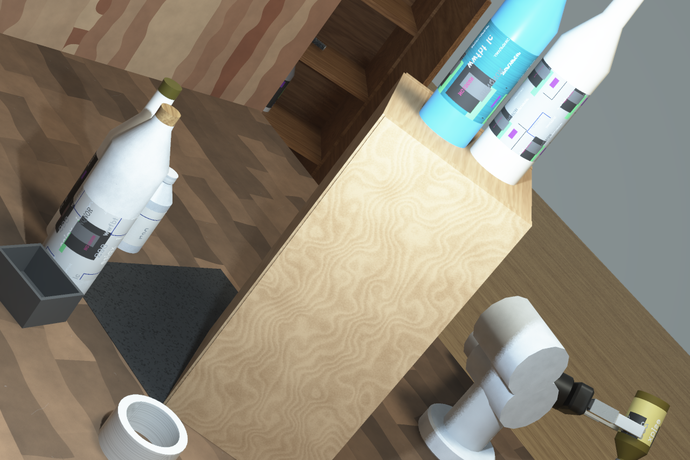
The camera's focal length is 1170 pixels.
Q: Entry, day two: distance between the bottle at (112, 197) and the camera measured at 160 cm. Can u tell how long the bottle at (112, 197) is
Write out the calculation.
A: Depth = 160.0 cm (your figure)
Edges: (62, 268), (173, 107)
Span in pixels = sqrt((173 - 62)^2 + (268 - 107)^2) = 196 px
Actual span = depth * span in pixels / focal length = 160.0 * 196 / 1170 = 26.8 cm
